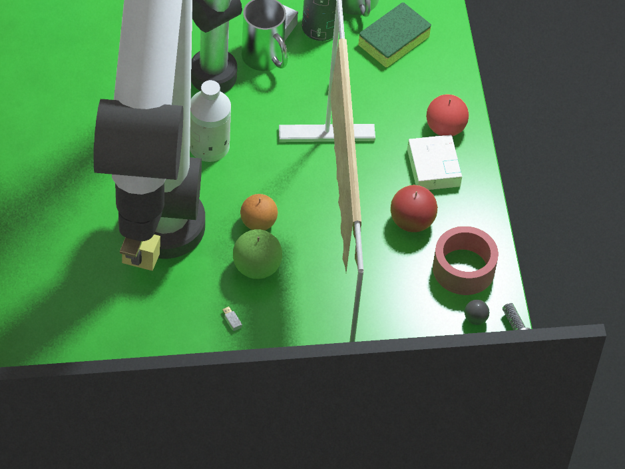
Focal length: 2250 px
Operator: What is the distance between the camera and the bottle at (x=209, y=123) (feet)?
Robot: around 11.9 feet
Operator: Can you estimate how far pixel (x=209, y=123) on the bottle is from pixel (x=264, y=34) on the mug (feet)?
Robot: around 0.7 feet
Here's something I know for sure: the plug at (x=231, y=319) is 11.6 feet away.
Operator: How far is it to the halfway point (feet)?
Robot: 5.8 feet
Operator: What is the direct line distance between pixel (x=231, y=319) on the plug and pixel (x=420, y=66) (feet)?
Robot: around 2 feet
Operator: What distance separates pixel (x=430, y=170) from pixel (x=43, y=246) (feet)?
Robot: around 2.1 feet
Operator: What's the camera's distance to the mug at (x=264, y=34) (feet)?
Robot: around 12.4 feet
